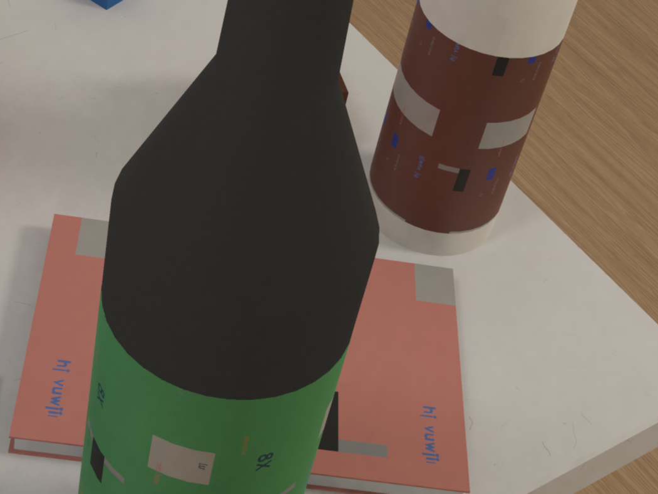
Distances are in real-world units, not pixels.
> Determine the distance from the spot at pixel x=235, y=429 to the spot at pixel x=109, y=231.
68 millimetres or so.
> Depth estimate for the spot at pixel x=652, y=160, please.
Estimated at 1973 millimetres.
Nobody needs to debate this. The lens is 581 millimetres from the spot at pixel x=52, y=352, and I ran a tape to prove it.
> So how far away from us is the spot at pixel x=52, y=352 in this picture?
That's 581 millimetres.
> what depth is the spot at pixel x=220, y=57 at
It's 360 millimetres away.
